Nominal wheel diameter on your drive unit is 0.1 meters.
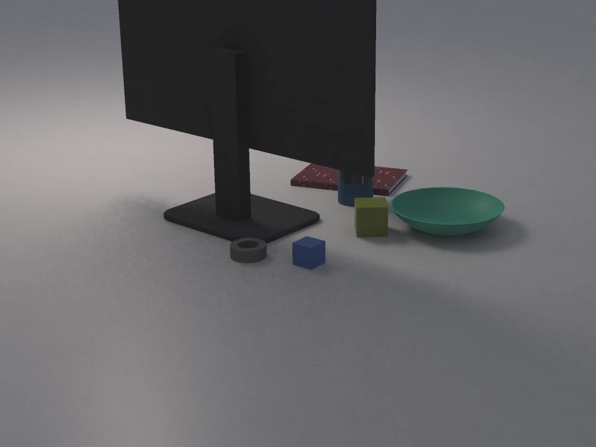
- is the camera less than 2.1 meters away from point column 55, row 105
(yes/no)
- No.
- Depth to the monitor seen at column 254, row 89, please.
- 1.7 meters.
